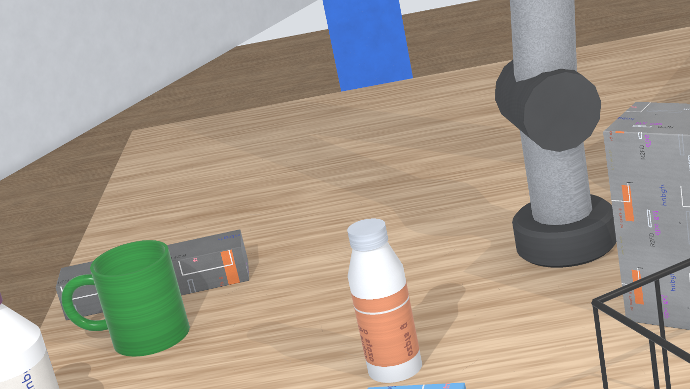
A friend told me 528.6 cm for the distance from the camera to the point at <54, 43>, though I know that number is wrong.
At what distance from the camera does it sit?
457 cm
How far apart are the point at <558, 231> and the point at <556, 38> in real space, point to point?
17.3 cm
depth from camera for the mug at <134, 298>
109.7 cm
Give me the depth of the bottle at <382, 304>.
96.8 cm
